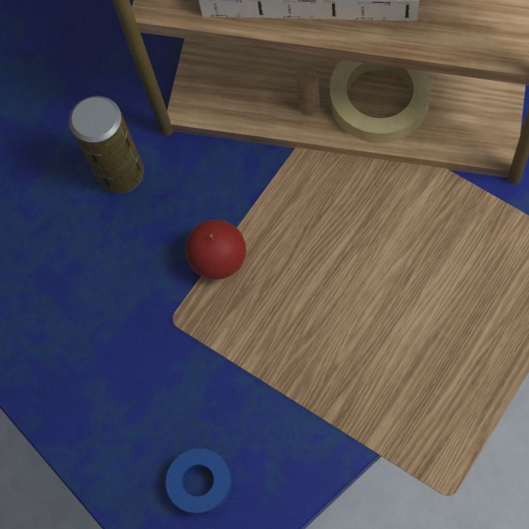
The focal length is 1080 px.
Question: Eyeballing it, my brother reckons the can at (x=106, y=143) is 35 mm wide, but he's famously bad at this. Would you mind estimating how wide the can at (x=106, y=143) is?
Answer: The width across the can at (x=106, y=143) works out to 52 mm.

